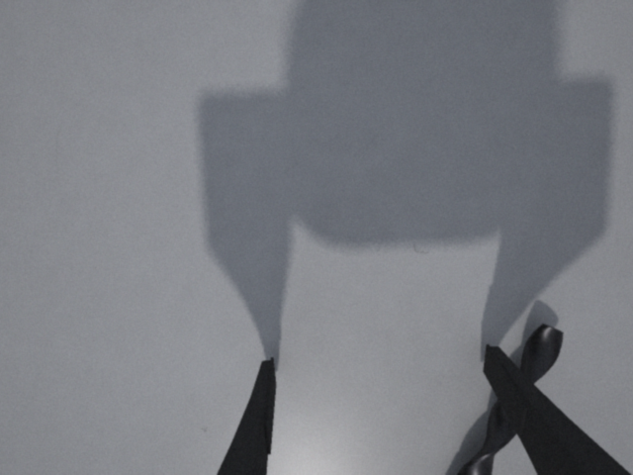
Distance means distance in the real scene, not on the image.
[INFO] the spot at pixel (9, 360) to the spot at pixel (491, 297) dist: 16.2 cm
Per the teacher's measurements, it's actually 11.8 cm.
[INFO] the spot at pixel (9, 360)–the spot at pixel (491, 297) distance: 11.8 cm
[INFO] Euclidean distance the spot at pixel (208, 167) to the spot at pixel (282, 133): 1.9 cm
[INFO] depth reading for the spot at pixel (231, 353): 11 cm
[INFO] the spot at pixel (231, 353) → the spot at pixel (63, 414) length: 4.4 cm
